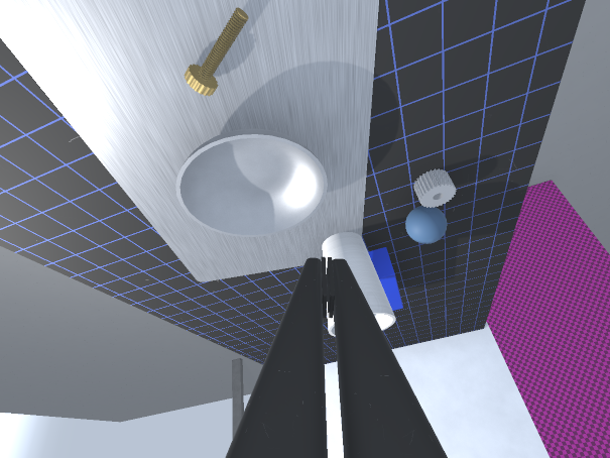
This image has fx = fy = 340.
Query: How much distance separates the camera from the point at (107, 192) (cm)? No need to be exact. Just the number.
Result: 28
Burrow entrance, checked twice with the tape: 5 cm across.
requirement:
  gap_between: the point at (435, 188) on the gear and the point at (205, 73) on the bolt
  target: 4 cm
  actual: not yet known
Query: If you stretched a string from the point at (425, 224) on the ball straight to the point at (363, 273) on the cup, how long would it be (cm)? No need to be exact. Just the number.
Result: 8
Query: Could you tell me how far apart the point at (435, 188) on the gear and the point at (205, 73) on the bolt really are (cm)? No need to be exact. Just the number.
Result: 21
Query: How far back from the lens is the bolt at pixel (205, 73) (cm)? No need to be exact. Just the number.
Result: 20
